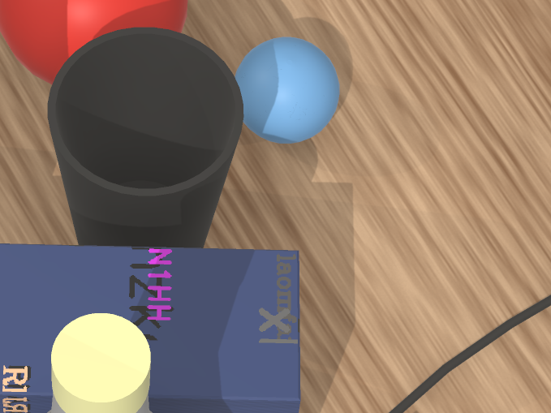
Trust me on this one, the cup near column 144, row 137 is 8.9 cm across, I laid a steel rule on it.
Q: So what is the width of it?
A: 8.9 cm
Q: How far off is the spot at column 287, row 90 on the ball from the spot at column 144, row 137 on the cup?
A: 7.7 cm
